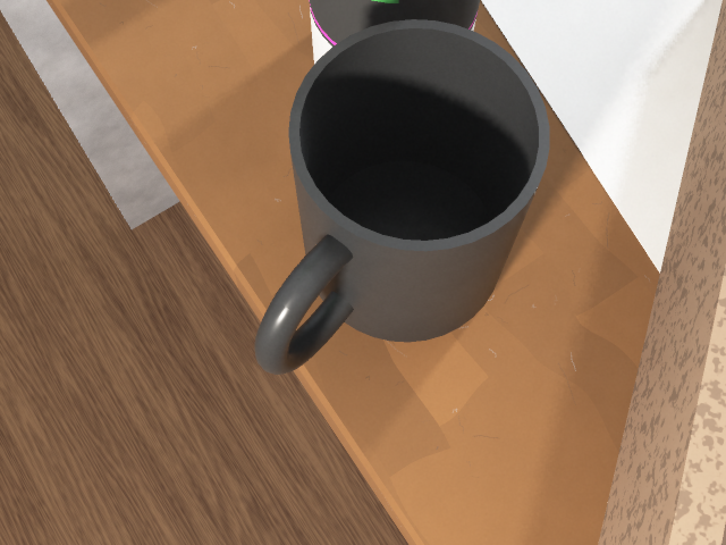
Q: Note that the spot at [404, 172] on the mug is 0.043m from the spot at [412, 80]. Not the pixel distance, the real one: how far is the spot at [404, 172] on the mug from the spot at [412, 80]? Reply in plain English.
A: A straight line from the spot at [404, 172] on the mug to the spot at [412, 80] would be 0.043m long.
